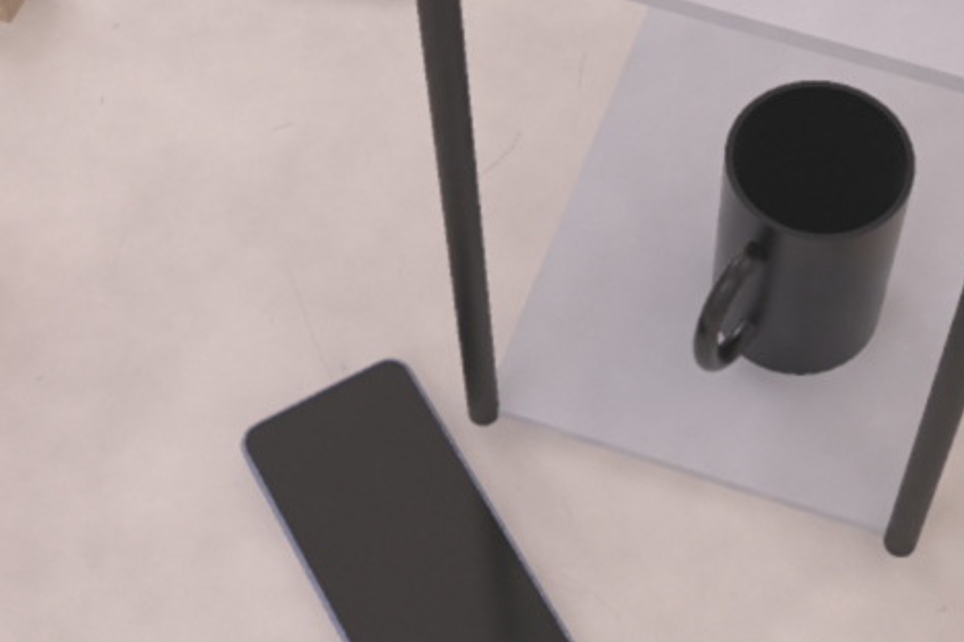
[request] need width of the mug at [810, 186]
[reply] About 70 mm
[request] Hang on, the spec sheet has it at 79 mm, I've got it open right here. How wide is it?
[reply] 79 mm
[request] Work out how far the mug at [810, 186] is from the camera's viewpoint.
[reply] About 960 mm
